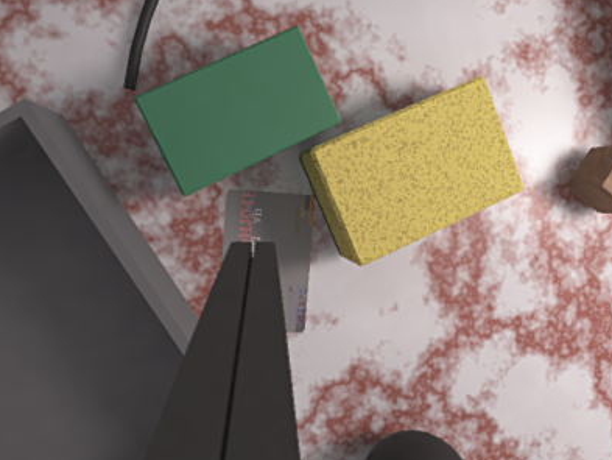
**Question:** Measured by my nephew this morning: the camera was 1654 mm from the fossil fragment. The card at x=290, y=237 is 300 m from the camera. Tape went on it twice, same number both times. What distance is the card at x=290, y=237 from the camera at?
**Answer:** It looks closer to 295 mm, so I'd double-check that 300 m.

